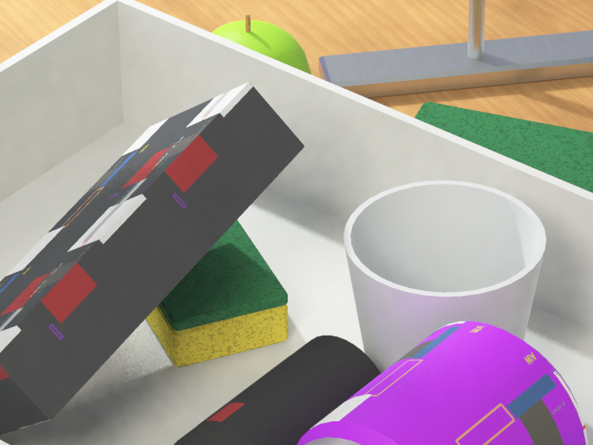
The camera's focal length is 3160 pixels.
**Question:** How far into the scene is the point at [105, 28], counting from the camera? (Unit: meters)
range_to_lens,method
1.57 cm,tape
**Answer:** It looks closer to 1.57 m, so I'd double-check that 1.57 cm.

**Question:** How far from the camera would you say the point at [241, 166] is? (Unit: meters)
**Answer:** about 1.38 m

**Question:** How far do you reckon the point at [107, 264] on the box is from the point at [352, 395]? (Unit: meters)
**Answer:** about 0.12 m

